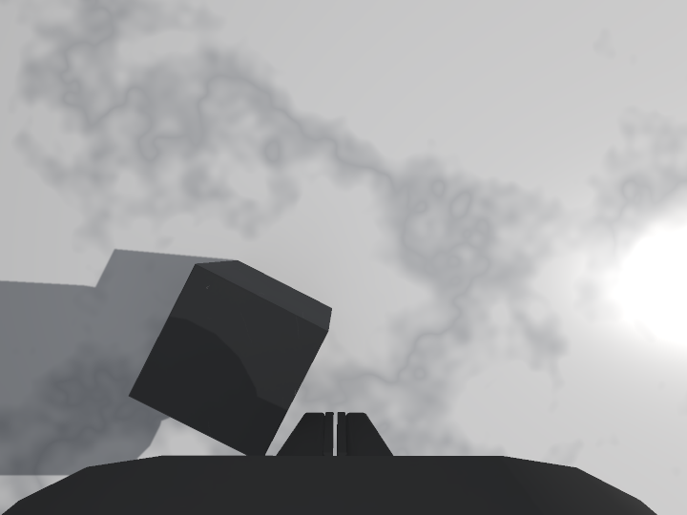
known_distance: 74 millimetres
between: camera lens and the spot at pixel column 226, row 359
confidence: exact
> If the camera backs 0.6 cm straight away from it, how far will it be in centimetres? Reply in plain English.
Going by the figure you gave, it's 8 cm.
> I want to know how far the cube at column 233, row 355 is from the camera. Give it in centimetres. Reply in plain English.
The depth is 7.4 cm.
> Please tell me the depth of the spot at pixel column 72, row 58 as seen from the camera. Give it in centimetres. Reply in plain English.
Depth: 10.4 cm.
